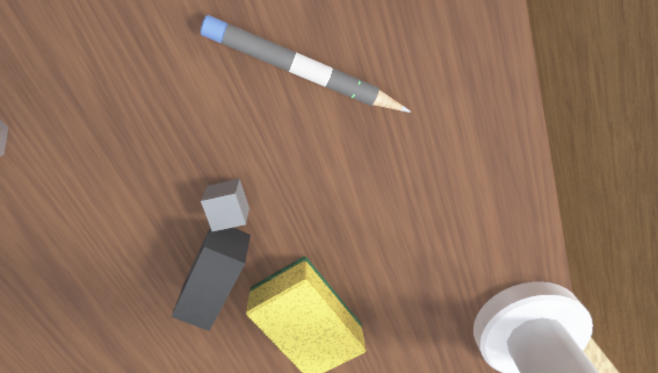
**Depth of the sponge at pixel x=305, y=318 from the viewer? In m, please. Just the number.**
0.346

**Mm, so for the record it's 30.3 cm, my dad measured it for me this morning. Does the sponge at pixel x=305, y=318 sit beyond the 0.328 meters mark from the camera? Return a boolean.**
False

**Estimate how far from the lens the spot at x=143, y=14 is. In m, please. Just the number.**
0.244

